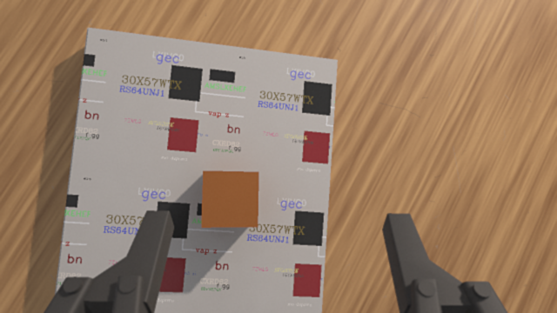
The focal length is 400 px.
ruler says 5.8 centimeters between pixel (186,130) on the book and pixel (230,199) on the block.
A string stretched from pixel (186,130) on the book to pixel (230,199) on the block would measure 5.8 centimeters.
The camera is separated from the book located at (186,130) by 25 centimeters.
